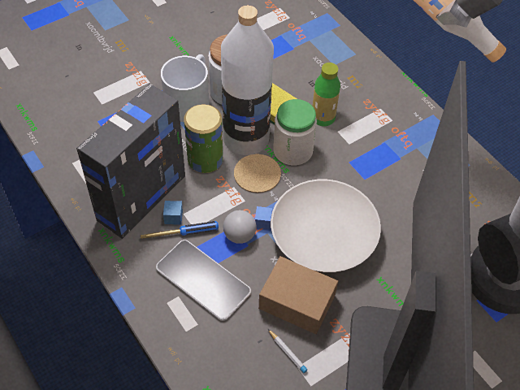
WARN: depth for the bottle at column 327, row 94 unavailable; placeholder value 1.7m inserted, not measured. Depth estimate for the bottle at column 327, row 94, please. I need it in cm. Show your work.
Real span ≈ 4.6 cm
Opposite edges: (313, 92), (338, 96)
Span in the image = √((338 - 313)² + (96 - 92)²) = 25 px
Focal length ≈ 780 px
Depth = focal length × real span / span in the image = 780 × 4.6 / 25 = 143.5 cm
